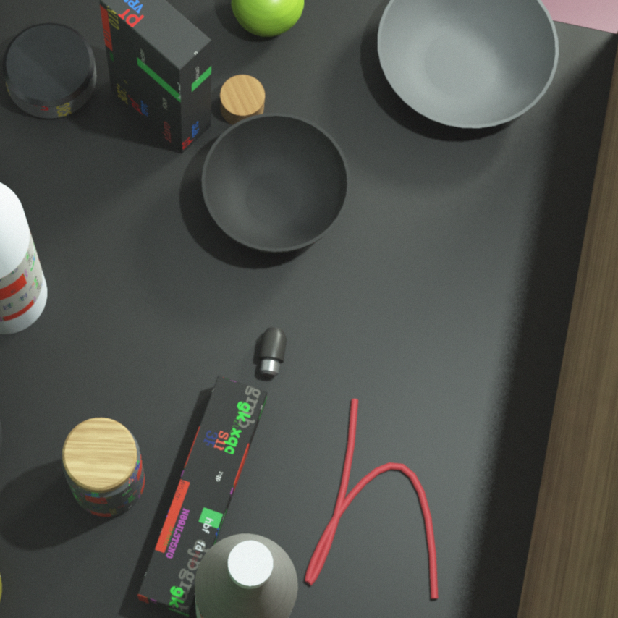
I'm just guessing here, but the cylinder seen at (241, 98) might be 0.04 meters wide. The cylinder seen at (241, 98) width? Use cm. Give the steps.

Depth ≈ 146.0 cm
Endpoints: (220, 105), (263, 89)
Size in pixels = √((263 − 220)² + (105 − 89)²) = 46 px
Focal length ≈ 1590 px
True size = depth × size in pixels ÷ focal length = 146.0 × 46 ÷ 1590 = 4.2 cm
